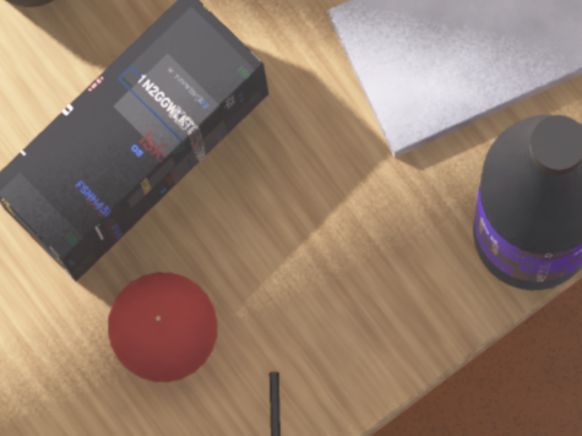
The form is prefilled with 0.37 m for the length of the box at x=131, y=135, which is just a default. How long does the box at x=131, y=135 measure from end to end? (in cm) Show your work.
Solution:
Depth ≈ 199.2 cm
Opposite edges: (30, 234), (234, 35)
Size in the image = sqrt((234 - 30)^2 + (234 - 35)^2) = 285 px
Focal length ≈ 3280 px
True size = depth * size in the image / focal length = 199.2 * 285 / 3280 = 17.3 cm
